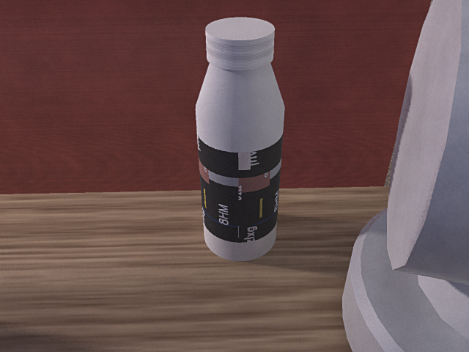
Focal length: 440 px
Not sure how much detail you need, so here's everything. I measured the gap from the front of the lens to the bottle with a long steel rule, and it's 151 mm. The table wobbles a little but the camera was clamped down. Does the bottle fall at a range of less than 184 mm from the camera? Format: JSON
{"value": true}
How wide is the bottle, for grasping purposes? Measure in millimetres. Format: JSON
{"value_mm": 31}
